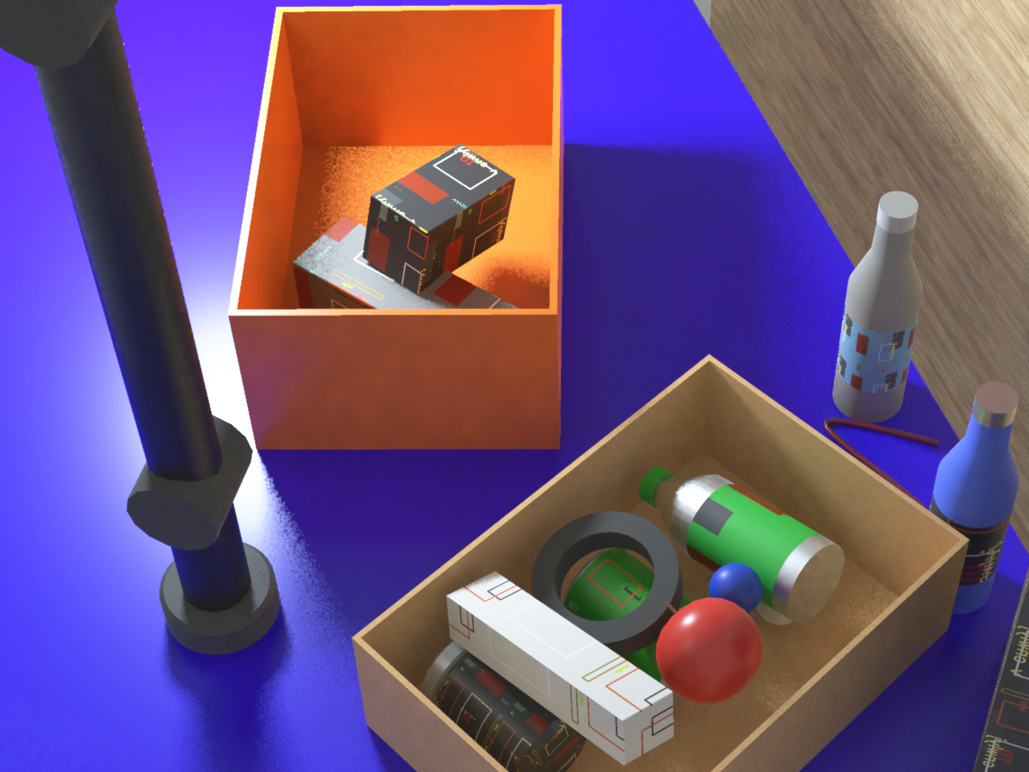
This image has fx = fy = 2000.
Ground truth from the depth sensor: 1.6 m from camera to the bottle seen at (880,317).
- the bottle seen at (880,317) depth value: 1.6 m
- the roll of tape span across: 0.11 m
